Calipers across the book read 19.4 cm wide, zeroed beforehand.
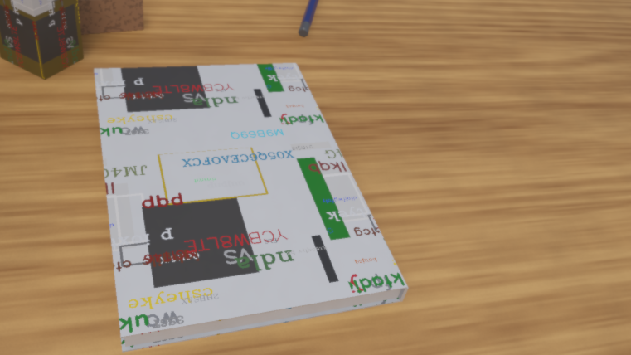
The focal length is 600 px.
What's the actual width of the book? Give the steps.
Actual size = 19.4 cm, as given
Answer: 19.4 cm
